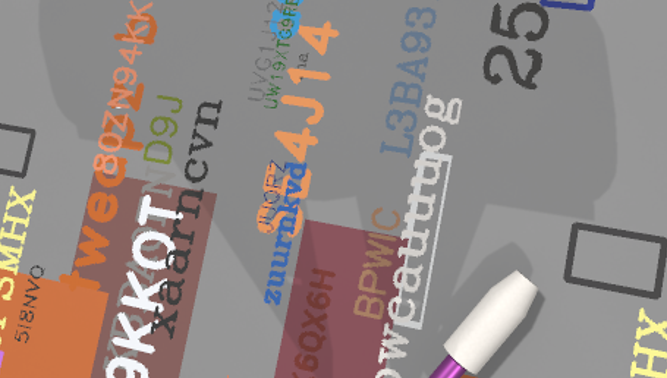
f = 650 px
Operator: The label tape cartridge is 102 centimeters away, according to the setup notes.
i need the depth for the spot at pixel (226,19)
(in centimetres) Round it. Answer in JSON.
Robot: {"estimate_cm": 18}
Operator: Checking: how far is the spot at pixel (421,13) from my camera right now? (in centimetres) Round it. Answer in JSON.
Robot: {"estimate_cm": 16}
